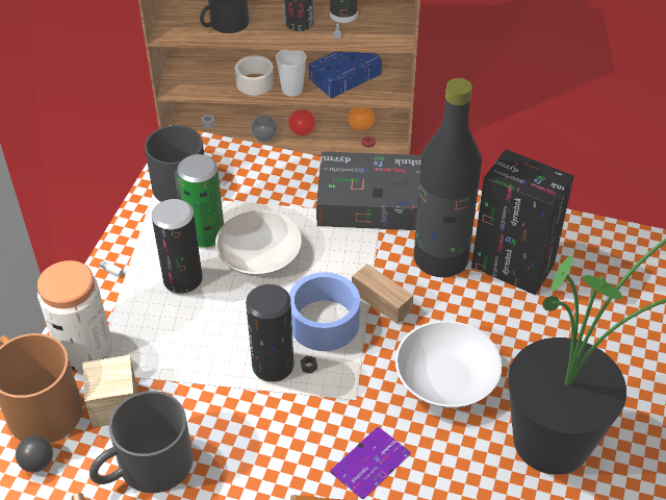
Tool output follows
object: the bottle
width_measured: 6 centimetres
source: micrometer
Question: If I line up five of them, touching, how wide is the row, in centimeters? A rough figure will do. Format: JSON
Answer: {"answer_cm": 30}

